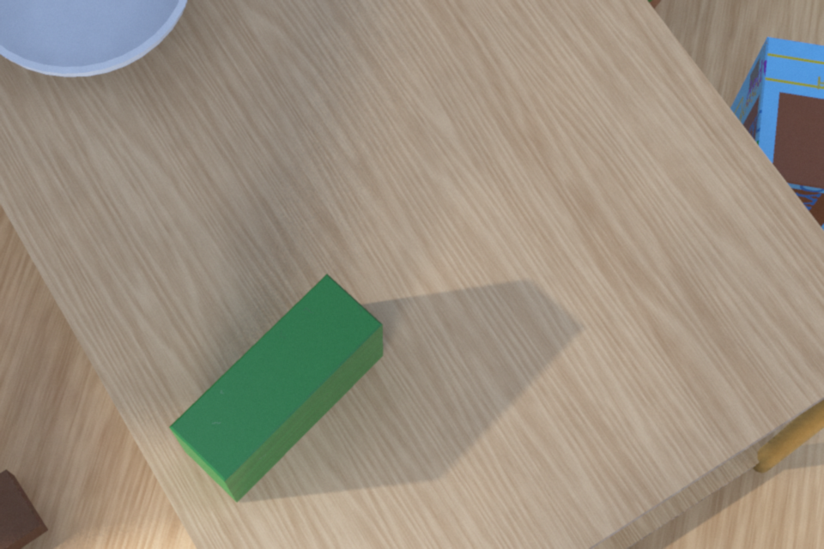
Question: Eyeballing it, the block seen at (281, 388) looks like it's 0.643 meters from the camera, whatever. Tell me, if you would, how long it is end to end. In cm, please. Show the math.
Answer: Depth ~ 49.9 cm
Edge pixels: (201, 466), (362, 305)
Apparent span = sqrt((362 - 201)**2 + (466 - 305)**2) = 228 px
Focal length ~ 1400 px
Actual span = depth * apparent span / focal length = 49.9 * 228 / 1400 = 8.1 cm
